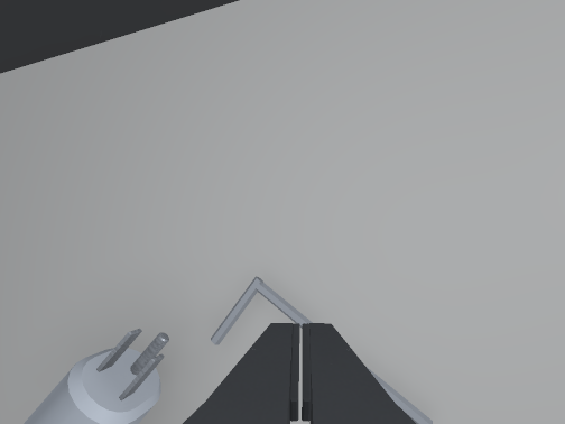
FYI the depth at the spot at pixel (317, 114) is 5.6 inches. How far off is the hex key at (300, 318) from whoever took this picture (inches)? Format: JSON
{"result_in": 5}
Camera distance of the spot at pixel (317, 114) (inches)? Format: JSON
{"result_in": 5.6}
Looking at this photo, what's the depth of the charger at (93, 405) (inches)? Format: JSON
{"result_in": 4.2}
